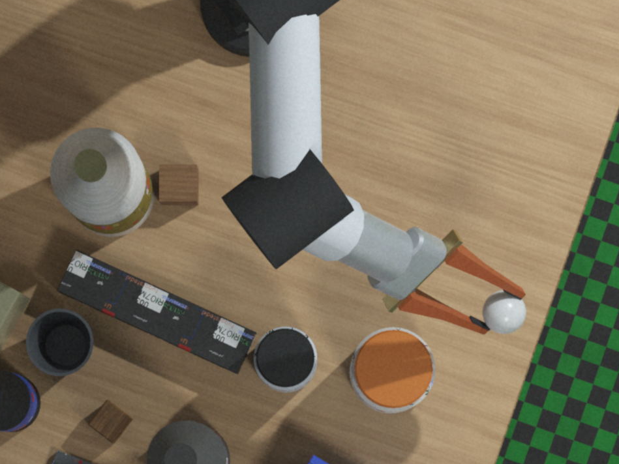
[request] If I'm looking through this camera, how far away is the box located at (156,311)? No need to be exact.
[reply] 3.1 metres.
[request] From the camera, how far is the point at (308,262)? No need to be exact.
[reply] 3.1 metres.
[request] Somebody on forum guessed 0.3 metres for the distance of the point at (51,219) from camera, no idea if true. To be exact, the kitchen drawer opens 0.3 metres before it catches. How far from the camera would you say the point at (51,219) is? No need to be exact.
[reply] 3.1 metres.
